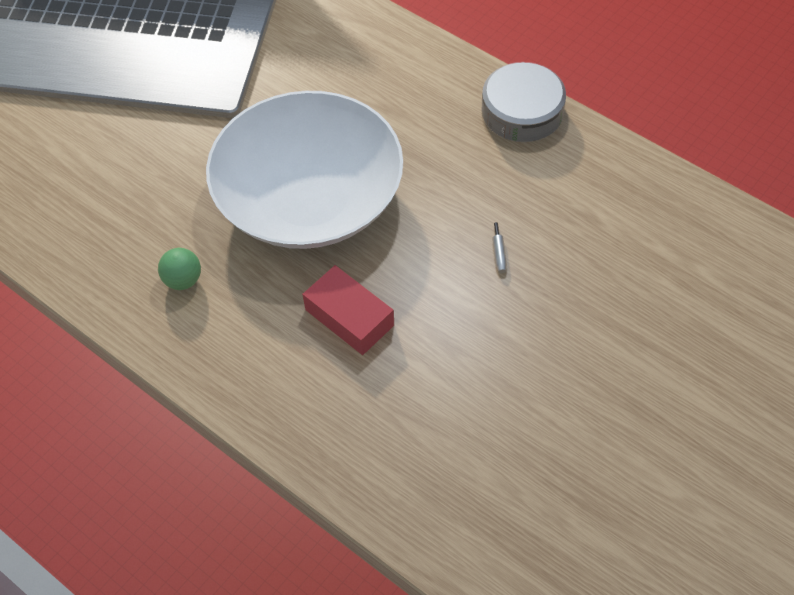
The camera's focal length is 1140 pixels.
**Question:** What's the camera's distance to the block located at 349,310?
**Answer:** 103.4 cm

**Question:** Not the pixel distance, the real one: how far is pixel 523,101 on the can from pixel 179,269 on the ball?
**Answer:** 38.4 cm

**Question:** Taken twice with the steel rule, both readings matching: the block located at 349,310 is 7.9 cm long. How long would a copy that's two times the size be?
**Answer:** 15.8 cm

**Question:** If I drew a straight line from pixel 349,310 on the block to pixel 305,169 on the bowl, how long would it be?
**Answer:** 19.1 cm

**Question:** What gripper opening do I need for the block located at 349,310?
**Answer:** 4.8 cm

